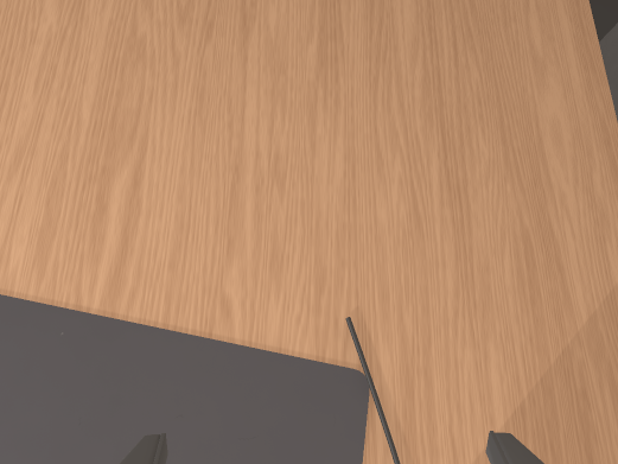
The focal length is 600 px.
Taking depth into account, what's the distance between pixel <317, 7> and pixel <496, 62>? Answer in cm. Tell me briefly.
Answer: That's roughly 17.6 centimetres.
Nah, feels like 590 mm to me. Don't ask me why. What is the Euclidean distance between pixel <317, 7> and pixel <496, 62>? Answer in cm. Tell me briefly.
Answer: Just about 17.6 centimetres.
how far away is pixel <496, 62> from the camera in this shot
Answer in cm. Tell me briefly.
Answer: Around 57.5 centimetres.
